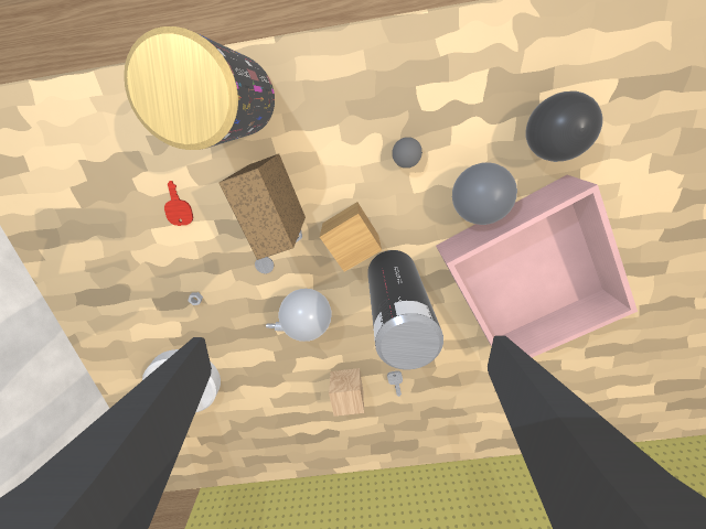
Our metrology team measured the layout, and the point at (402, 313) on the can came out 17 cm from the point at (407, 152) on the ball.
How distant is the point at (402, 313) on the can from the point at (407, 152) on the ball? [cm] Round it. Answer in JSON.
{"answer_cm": 17}
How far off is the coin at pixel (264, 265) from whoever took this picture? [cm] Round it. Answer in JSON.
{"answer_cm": 45}
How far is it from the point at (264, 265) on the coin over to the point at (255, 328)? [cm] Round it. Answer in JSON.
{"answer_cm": 10}
